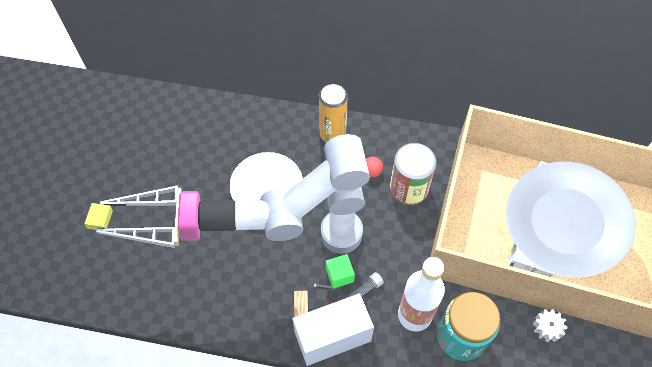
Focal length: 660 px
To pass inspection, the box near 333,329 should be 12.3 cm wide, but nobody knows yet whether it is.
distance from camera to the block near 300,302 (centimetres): 113.1
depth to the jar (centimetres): 101.3
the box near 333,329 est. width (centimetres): 12
